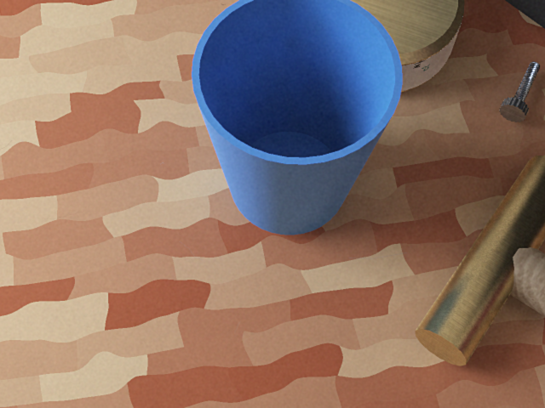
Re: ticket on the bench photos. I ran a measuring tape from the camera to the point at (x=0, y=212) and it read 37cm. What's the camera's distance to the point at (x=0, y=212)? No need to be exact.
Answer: 37cm
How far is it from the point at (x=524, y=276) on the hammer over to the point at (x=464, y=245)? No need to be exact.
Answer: 3cm
